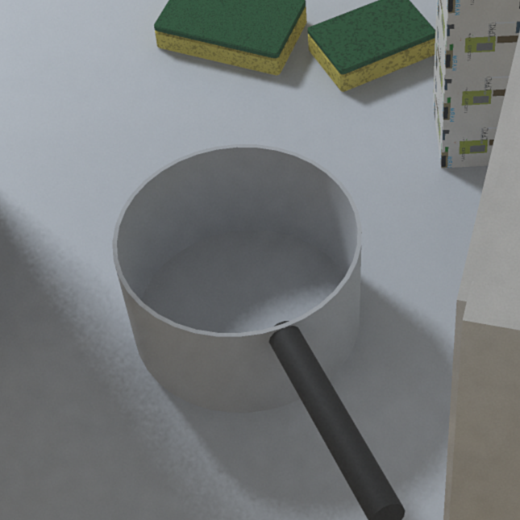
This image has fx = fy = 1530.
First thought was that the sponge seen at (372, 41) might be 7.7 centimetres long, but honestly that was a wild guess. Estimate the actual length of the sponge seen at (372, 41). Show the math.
Depth ≈ 127.8 cm
Edges: (319, 62), (426, 19)
Span in pixels = √((426 - 319)² + (62 - 19)²) = 115 px
Actual span = depth · span in pixels / focal length = 127.8 · 115 / 1530 = 9.6 cm
